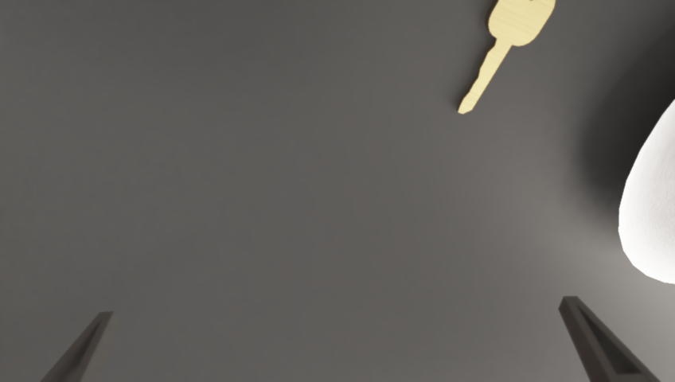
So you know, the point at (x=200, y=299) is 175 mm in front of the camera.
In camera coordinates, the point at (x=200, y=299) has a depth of 175 mm.
